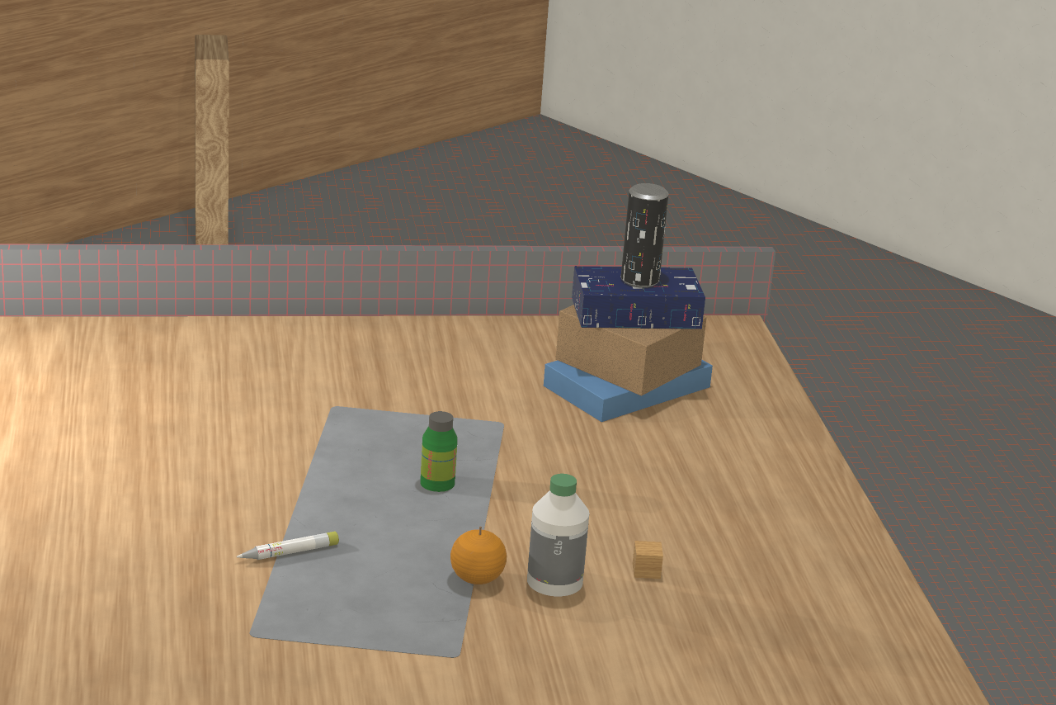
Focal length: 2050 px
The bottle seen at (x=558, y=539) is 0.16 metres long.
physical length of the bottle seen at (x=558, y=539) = 0.16 metres
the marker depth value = 2.66 metres
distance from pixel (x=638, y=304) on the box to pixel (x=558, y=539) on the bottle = 0.58 metres
